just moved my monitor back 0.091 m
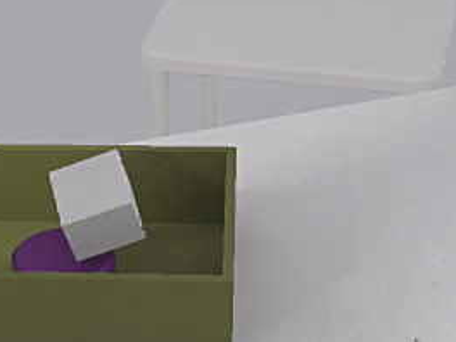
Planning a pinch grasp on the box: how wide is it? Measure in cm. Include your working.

Depth ~ 125.9 cm
Edge pixels: (60, 217), (131, 193)
Span in pixels = sqrt((131 - 60)**2 + (217 - 193)**2) = 75 px
Focal length ~ 1600 px
Actual span = depth * span in pixels / focal length = 125.9 * 75 / 1600 = 5.9 cm
